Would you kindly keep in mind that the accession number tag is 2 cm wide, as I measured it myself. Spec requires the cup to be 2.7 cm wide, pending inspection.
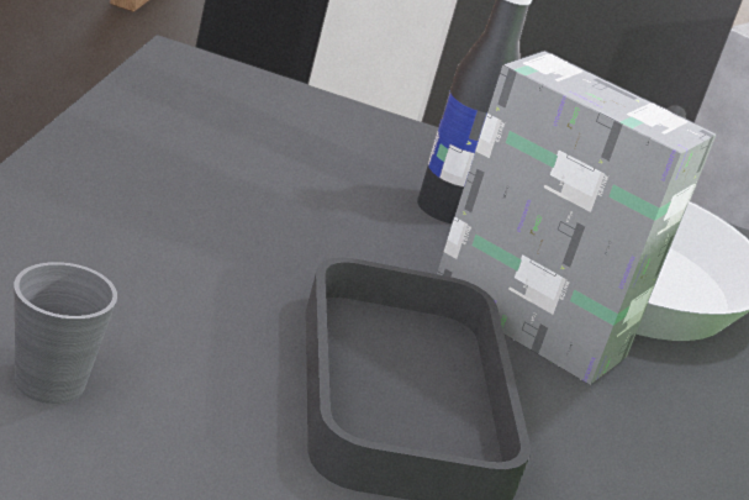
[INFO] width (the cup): 5.6 cm.
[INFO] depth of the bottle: 125 cm.
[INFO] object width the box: 16.8 cm.
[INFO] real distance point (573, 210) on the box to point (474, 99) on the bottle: 20 cm.
